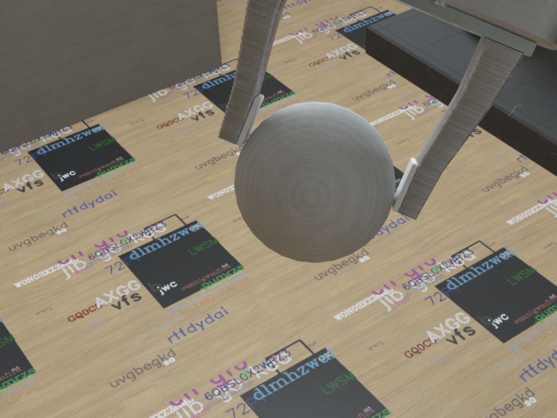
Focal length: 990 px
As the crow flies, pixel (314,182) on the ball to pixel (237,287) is 1.317 m.
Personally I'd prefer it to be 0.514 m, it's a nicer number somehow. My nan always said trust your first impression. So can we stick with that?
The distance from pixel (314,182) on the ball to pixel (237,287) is 1.317 m.
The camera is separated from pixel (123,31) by 2.029 m.
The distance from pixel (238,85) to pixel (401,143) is 1.613 m.
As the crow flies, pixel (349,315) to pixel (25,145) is 0.811 m.
